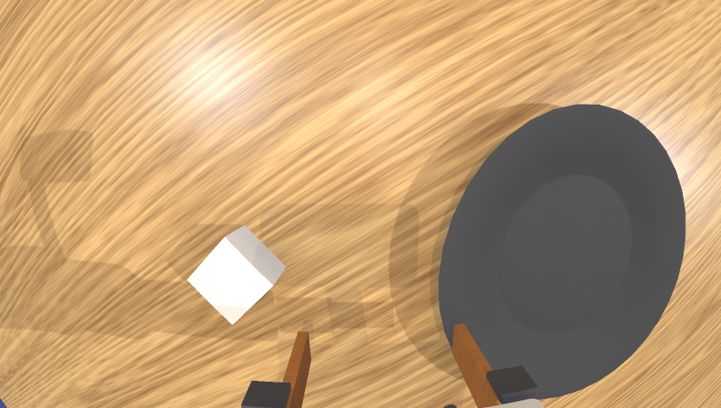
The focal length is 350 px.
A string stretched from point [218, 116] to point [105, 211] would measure 108 mm.
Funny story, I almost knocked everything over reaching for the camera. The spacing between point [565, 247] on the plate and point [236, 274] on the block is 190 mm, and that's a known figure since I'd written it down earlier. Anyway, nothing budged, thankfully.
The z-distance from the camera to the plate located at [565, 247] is 187 mm.
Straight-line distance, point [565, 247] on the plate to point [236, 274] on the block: 190 mm.
